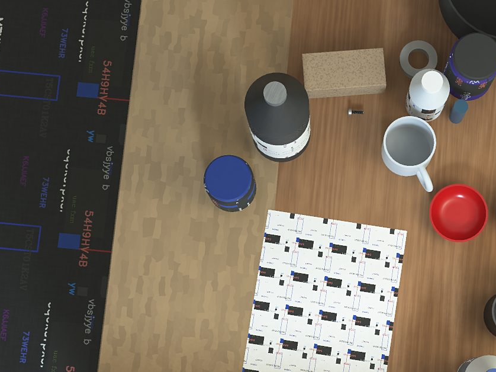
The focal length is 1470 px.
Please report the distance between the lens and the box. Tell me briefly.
2.17m.
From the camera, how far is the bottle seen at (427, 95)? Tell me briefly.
Somewhere near 2.09m.
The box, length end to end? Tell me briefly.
Probably 0.12m.
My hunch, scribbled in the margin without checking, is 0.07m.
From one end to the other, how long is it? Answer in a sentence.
It comes to about 0.12m.
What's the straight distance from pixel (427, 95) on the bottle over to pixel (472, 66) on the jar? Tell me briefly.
Around 0.08m, point to point.
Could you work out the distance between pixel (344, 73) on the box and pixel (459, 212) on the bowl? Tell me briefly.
approx 0.27m
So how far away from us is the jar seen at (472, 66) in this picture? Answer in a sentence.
I'd estimate 2.09m.
